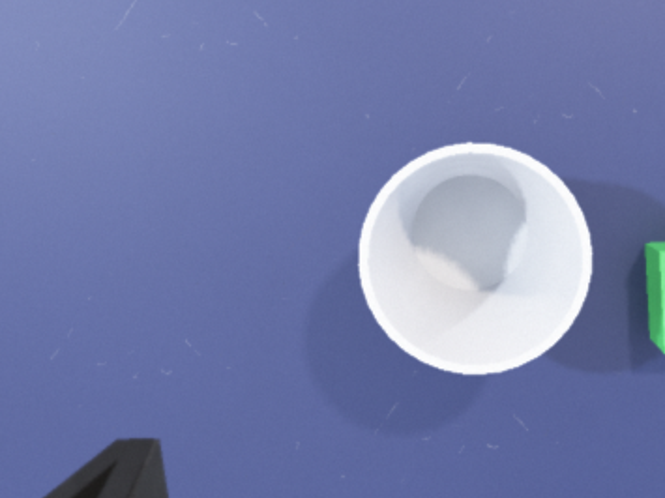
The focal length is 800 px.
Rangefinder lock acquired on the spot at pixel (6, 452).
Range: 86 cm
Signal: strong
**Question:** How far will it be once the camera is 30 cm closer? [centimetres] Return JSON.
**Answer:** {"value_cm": 56}

